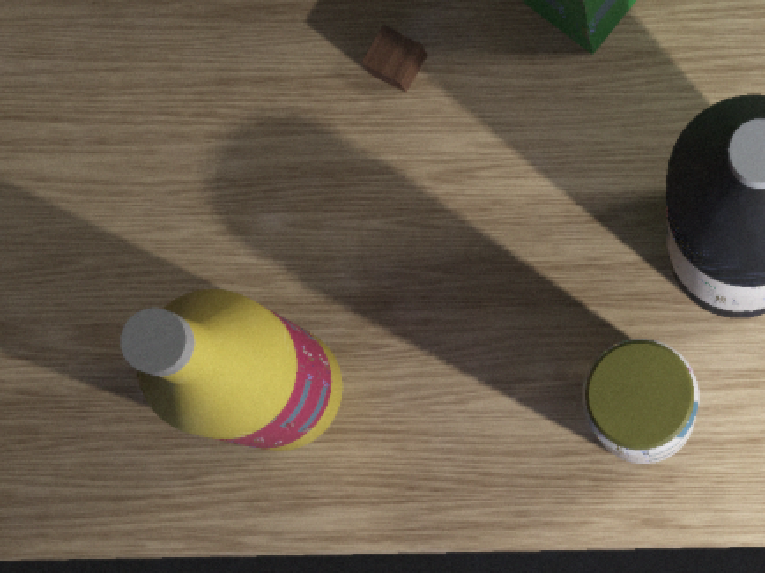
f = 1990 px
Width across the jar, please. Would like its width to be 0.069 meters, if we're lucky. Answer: 0.062 meters
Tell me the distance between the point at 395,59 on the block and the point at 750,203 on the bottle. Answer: 0.35 meters
